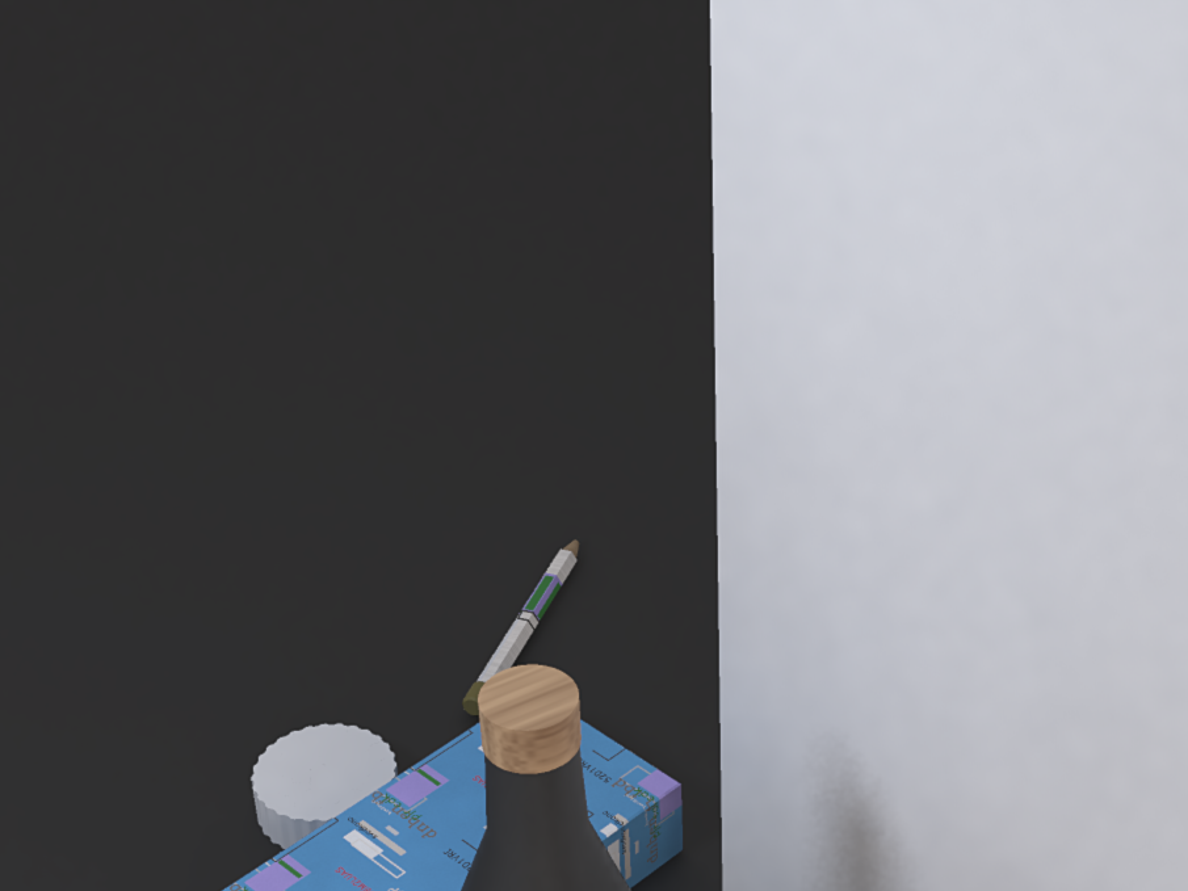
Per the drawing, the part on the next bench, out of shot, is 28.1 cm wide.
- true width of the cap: 6 cm
